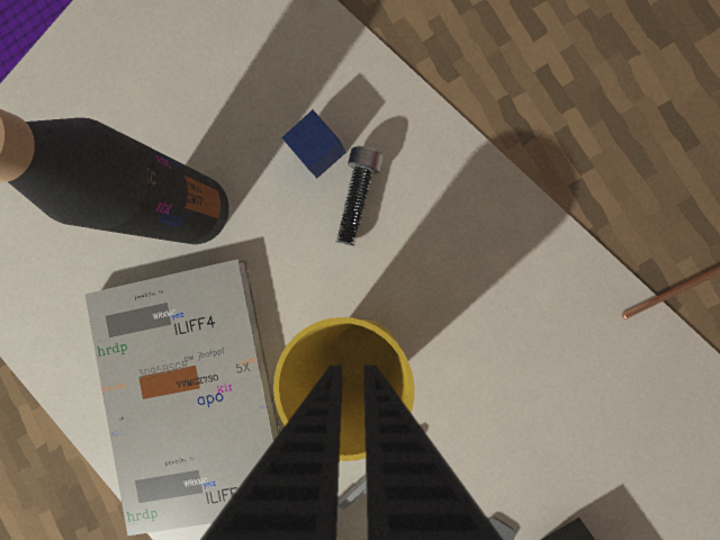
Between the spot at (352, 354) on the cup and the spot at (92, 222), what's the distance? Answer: about 7.4 inches
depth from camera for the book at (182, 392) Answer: about 12.4 inches
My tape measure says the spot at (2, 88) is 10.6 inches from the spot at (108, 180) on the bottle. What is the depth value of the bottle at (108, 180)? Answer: about 8.1 inches
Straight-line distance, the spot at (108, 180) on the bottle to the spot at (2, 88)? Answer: 10.6 inches
